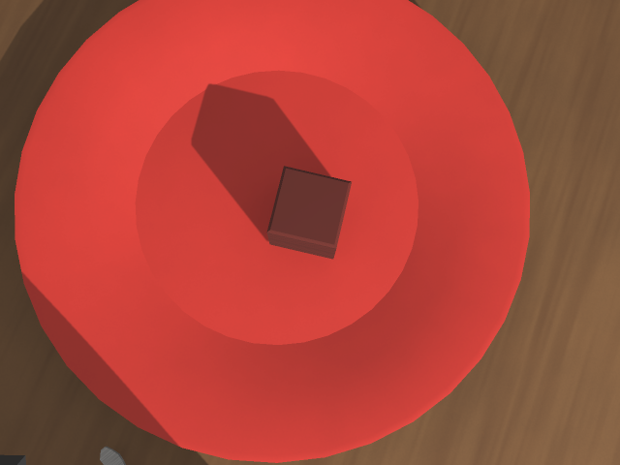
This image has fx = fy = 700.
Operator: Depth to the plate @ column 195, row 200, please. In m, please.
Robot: 0.333
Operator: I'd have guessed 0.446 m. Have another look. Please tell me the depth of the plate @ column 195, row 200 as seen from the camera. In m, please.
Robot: 0.333
